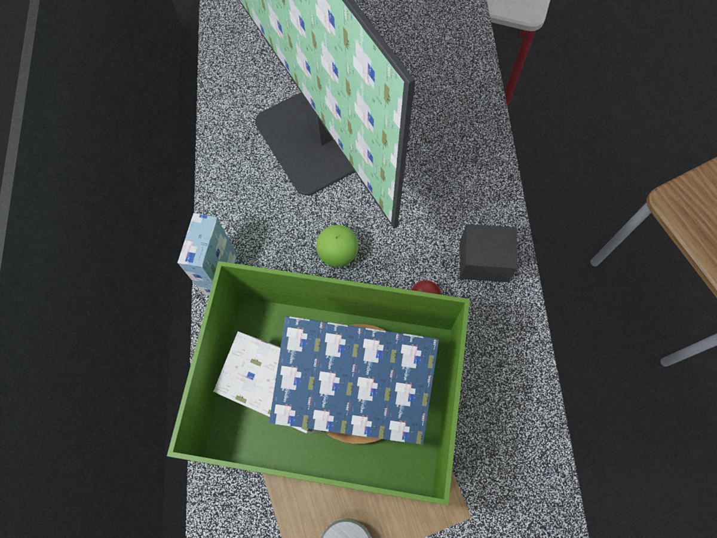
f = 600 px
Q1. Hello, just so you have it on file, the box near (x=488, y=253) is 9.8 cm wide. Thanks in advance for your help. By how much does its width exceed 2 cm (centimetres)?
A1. 7.8 cm

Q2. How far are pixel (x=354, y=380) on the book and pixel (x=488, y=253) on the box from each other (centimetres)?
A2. 34.2 cm

